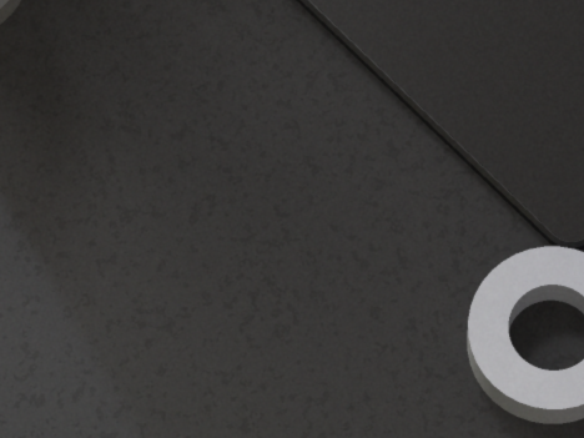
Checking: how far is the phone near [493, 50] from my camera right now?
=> approximately 1.96 m
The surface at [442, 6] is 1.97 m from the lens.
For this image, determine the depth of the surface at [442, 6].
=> 1.97 m
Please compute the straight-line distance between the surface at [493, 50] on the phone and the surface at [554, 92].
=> approximately 0.03 m
